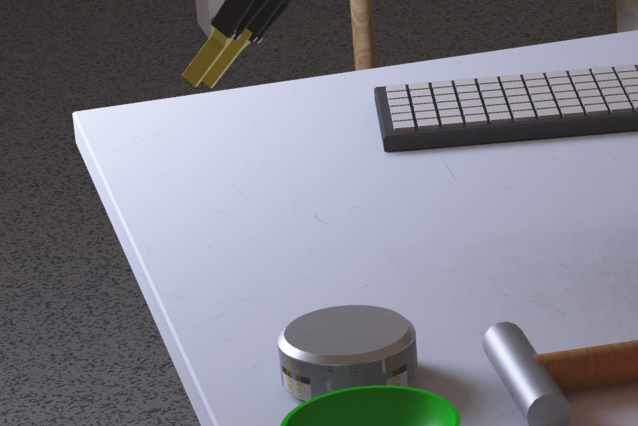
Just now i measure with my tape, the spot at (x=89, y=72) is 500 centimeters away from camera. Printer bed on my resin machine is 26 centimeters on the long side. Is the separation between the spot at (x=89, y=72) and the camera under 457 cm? no
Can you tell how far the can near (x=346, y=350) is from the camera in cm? That's 170 cm.
